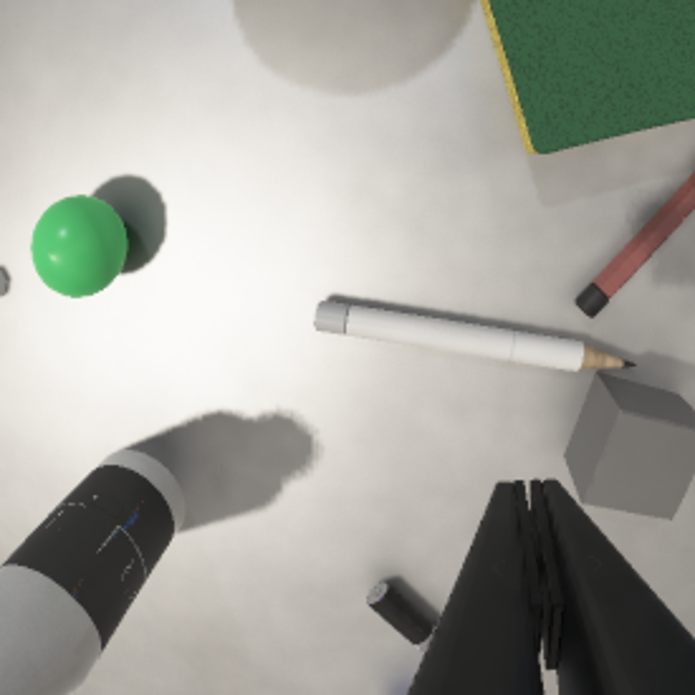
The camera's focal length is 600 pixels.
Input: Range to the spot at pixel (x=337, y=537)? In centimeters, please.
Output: roughly 26.6 cm
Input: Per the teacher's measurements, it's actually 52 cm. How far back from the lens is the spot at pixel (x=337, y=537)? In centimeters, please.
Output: 52 cm
